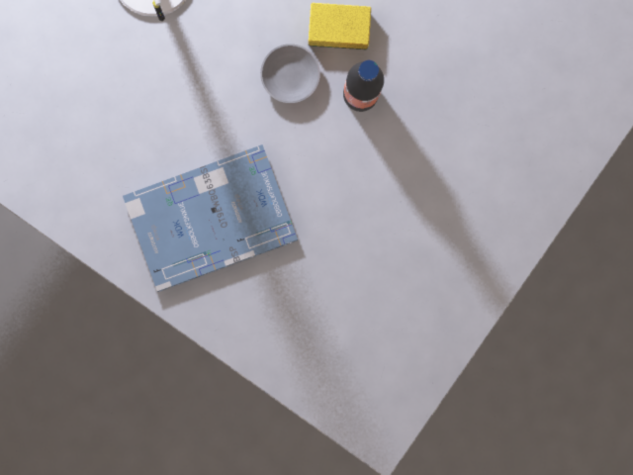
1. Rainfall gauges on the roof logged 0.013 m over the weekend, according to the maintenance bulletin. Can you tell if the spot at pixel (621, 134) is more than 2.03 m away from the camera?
Yes
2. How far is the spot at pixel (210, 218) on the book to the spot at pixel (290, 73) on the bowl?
About 0.28 m
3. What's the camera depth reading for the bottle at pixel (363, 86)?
About 2.21 m
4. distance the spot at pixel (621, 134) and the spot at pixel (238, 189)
About 0.65 m
